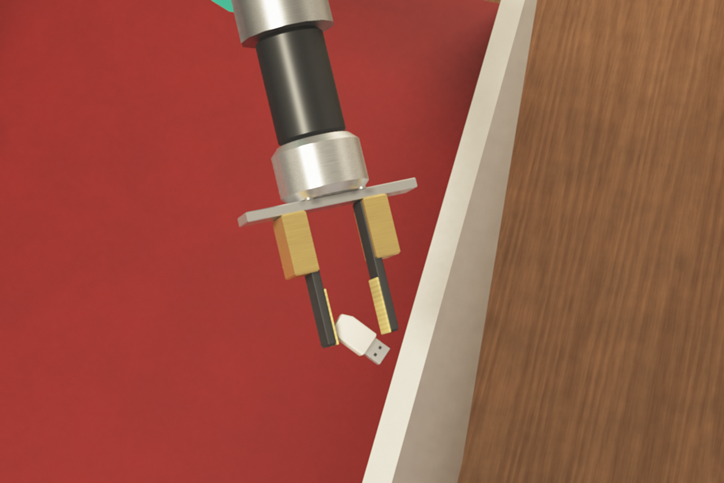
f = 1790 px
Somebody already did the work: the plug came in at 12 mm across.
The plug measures 12 mm across.
